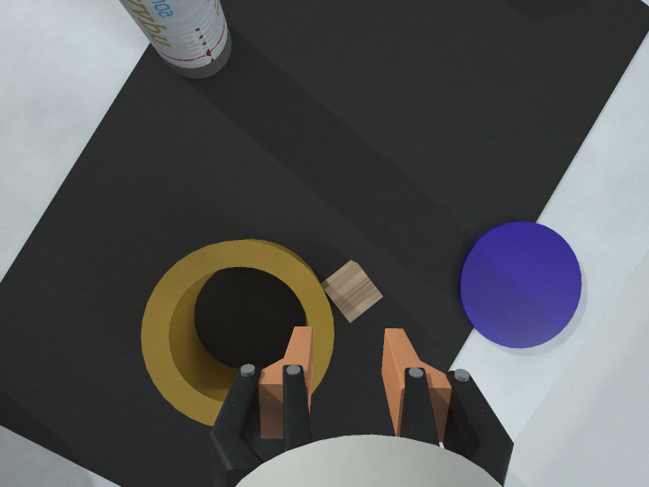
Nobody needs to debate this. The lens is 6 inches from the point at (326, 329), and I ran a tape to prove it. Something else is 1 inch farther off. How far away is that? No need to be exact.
7 inches.
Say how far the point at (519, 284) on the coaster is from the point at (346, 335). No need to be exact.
Approx. 4 inches.
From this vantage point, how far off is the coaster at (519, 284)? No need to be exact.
Approx. 8 inches.
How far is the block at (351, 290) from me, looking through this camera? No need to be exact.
Approx. 7 inches.
